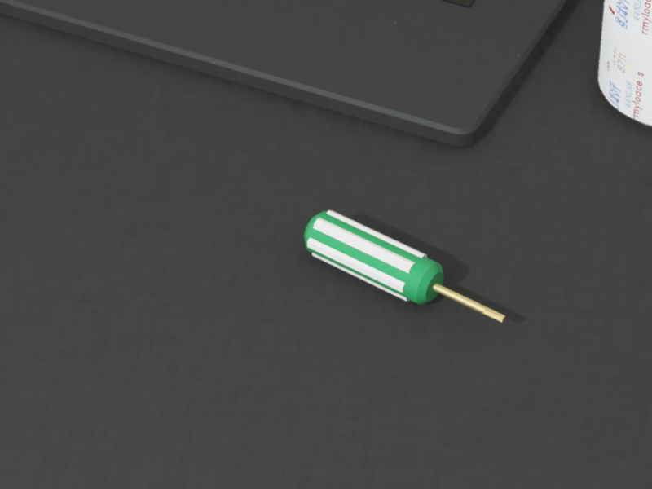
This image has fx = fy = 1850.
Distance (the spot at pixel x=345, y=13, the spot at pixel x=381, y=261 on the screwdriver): 204 mm
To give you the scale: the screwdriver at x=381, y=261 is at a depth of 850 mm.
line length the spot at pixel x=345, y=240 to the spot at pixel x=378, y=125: 113 mm
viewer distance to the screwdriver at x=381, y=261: 850 mm
